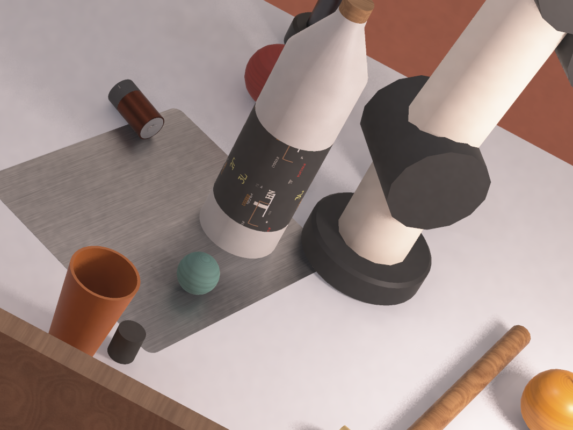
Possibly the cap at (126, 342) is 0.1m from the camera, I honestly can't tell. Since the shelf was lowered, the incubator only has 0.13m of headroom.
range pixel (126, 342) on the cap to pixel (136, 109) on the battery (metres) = 0.3
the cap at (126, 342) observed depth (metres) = 1.7
